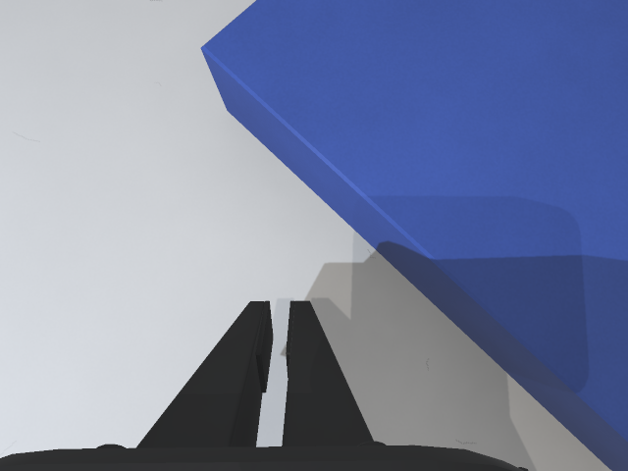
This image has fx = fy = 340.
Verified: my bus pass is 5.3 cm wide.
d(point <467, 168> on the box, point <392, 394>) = 7.4 cm
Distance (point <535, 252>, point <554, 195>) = 1.6 cm
